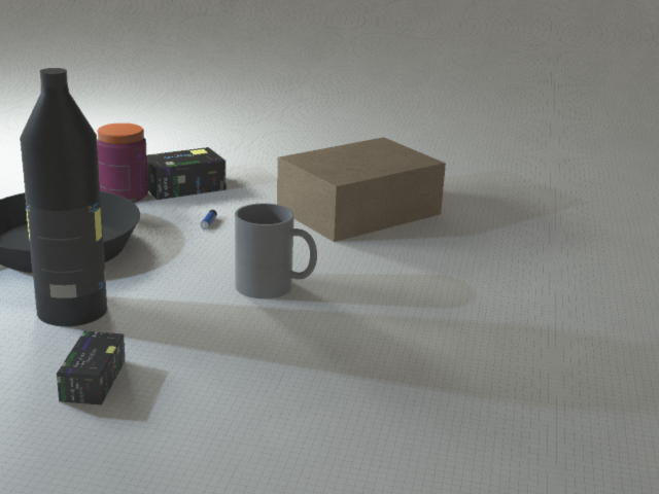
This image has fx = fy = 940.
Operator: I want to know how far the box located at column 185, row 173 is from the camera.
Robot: 1.578 metres.
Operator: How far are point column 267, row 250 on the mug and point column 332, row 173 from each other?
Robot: 0.27 metres.
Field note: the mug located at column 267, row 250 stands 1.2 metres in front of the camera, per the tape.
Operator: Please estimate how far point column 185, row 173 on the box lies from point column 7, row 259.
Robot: 0.366 metres.
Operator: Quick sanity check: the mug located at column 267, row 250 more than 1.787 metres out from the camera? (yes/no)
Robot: No.
